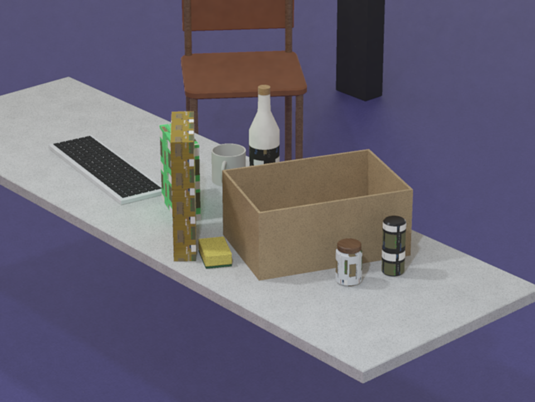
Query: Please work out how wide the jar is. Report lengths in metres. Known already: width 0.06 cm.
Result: That 0.06 cm doesn't fit this picture. I'd estimate 0.06m.
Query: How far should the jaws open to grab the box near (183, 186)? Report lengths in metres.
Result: 0.05m
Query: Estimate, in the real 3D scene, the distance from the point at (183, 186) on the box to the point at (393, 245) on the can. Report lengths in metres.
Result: 0.5m
